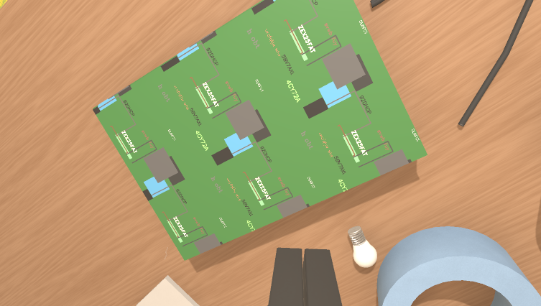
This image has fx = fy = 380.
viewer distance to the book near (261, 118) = 28 centimetres
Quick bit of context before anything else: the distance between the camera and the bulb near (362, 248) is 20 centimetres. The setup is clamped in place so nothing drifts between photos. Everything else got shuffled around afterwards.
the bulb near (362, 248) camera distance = 20 centimetres
